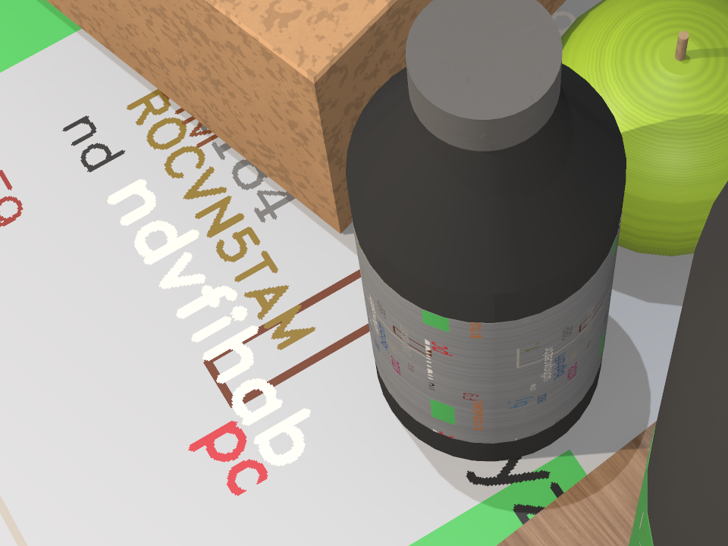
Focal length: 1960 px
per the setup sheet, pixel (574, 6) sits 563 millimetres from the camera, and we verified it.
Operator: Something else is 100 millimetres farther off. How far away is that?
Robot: 663 millimetres.
